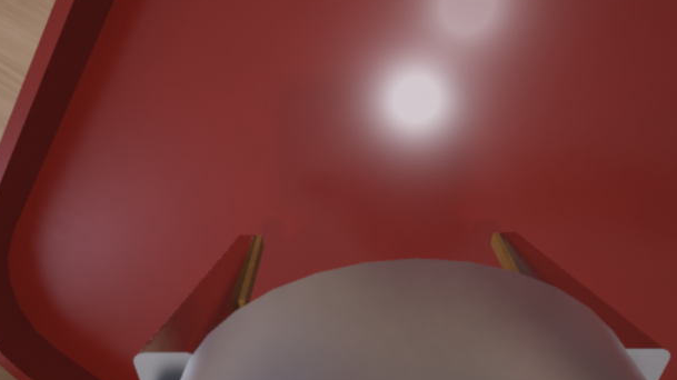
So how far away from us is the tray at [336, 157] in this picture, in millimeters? 161
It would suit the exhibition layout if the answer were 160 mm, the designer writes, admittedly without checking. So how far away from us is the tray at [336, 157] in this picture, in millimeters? 161
